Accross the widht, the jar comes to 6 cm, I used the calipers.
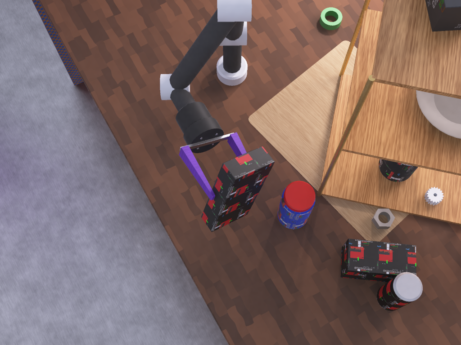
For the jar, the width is 6 cm.
